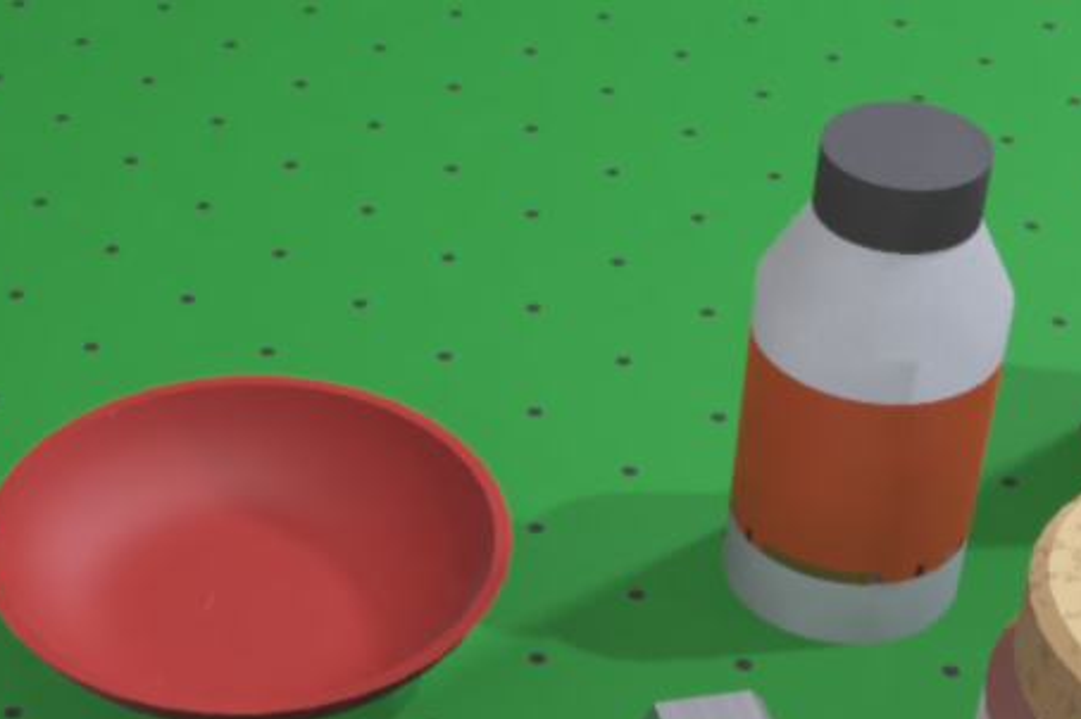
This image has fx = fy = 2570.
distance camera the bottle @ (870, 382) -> roughly 45.4cm
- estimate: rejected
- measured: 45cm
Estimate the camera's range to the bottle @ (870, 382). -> 45cm
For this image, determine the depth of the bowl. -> roughly 50.5cm
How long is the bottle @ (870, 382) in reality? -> roughly 10.2cm
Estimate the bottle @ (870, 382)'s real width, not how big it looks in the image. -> roughly 4.4cm
